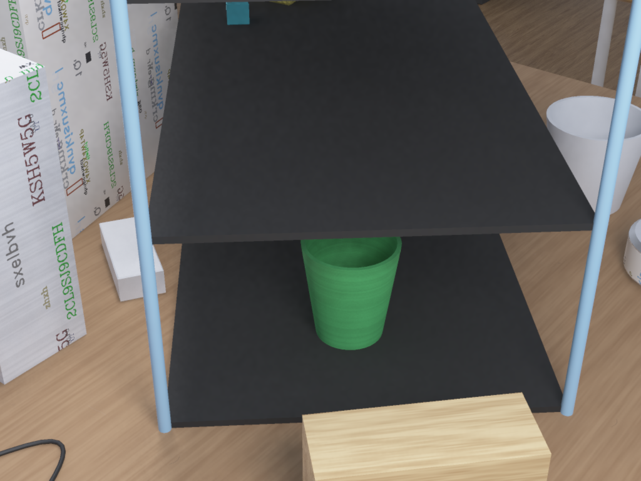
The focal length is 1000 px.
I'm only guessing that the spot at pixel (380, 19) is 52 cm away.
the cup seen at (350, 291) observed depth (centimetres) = 68
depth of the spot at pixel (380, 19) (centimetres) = 88
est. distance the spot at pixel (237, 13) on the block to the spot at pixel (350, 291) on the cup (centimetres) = 30
